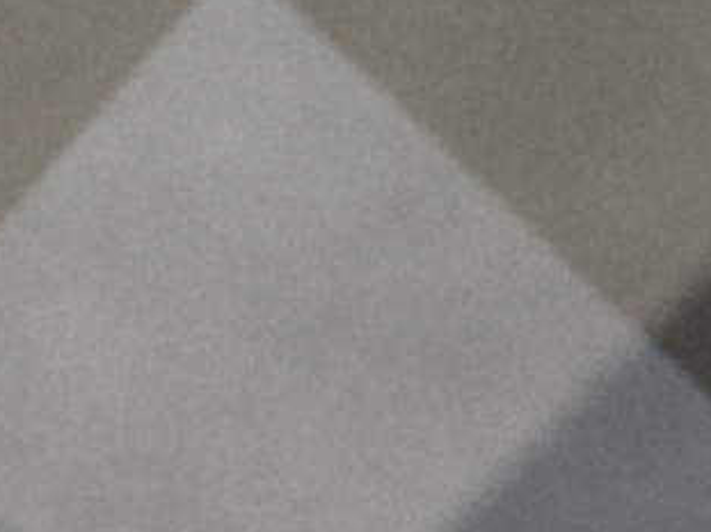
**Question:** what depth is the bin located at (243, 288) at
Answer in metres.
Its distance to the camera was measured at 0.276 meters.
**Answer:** 0.276 m

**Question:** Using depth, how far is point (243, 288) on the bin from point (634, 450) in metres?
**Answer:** 0.089 m

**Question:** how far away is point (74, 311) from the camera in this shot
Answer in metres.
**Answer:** 0.275 m

